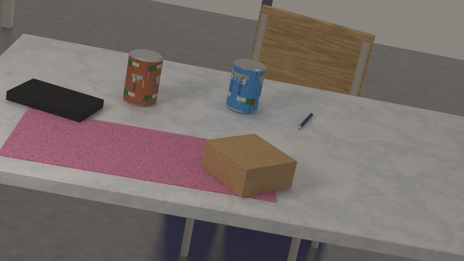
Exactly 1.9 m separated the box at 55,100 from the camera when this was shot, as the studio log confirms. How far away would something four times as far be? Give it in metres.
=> 7.6 m
